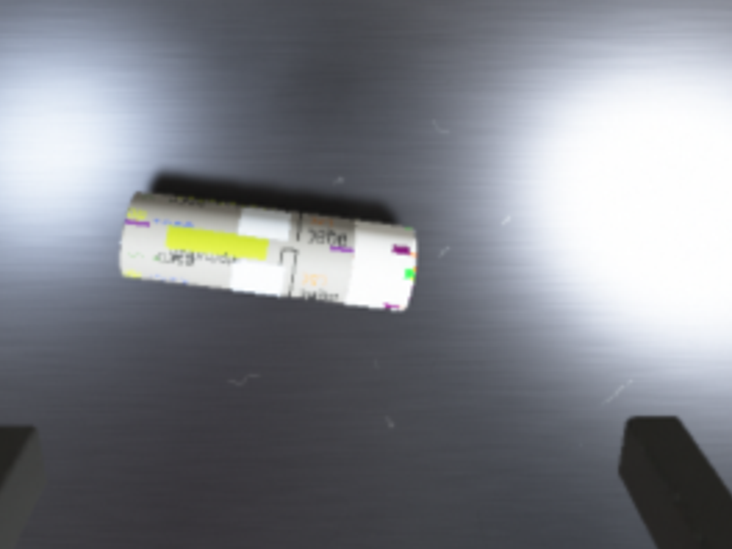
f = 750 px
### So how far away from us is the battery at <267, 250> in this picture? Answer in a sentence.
I'd estimate 177 millimetres.

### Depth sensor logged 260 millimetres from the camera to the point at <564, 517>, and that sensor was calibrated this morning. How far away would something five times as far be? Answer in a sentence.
That comes to 1300 millimetres.

